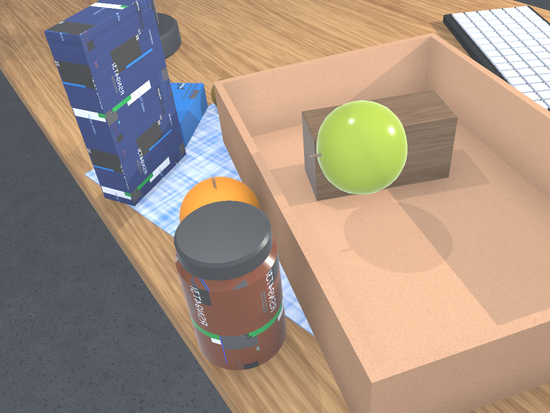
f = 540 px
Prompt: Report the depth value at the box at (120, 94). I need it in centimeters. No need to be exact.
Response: 49

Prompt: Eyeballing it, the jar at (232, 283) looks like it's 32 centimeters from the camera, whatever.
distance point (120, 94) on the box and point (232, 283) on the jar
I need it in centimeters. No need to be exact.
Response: 24

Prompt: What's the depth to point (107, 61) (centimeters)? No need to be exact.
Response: 46

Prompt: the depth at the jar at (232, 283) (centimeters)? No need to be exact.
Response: 33

